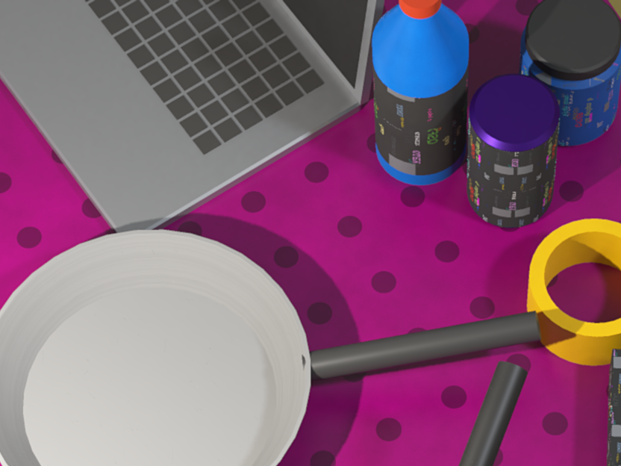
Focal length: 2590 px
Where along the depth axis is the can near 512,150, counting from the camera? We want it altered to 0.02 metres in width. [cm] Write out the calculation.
Physical span: about 6.4 cm
Edges: (468, 149), (556, 152)
Apparent span = sqrt((556 - 468)^2 + (152 - 149)^2) = 88 px
Depth = focal length * physical span / apparent span = 2590 * 6.4 / 88 = 188.4 cm
